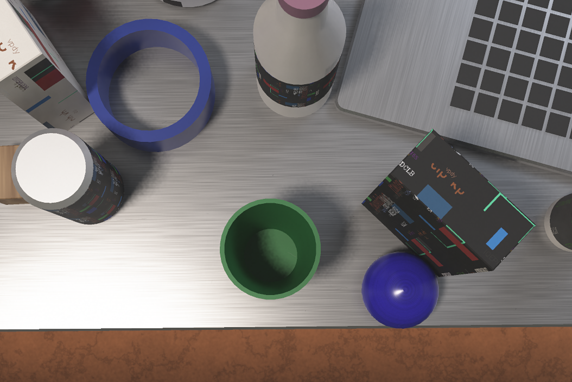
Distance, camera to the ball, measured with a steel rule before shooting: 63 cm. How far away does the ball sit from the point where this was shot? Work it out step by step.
Depth ~ 63.0 cm (from the question)
Answer: 63.0 cm
